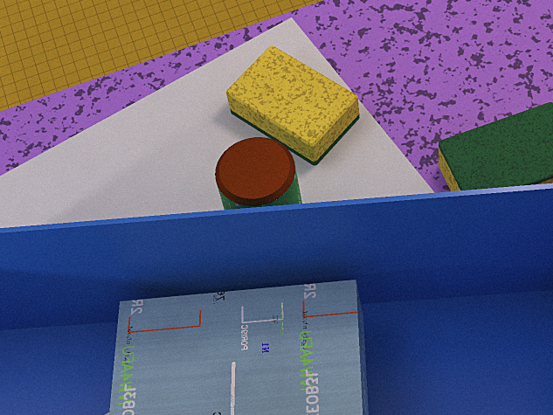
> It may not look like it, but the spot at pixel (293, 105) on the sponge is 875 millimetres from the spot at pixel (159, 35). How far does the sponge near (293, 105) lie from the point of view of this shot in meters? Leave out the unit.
0.975
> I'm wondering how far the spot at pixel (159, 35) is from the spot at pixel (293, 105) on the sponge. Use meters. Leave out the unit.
0.875
